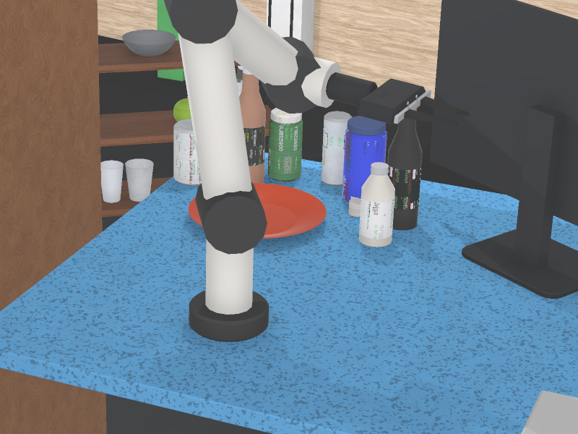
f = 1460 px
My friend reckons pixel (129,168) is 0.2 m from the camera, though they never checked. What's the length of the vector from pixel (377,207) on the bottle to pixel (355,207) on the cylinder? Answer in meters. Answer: 0.14
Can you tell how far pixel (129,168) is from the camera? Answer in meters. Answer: 4.17
